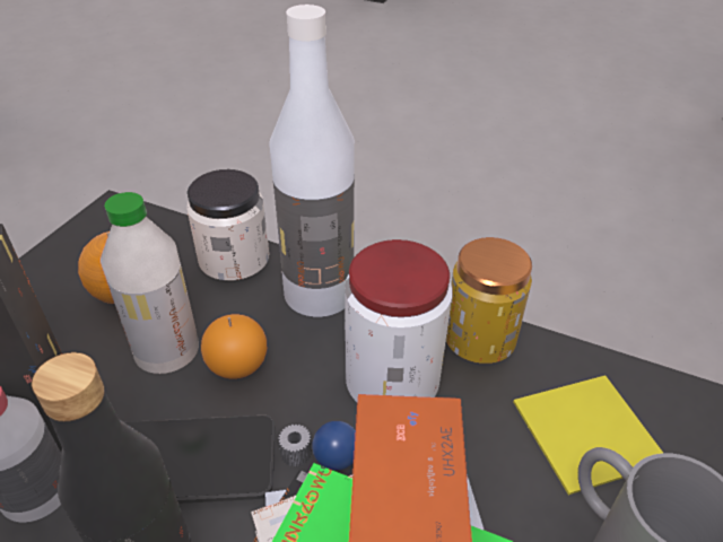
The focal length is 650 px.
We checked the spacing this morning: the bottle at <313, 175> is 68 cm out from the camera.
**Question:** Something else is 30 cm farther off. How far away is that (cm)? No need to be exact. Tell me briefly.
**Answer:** It works out to 98 cm.

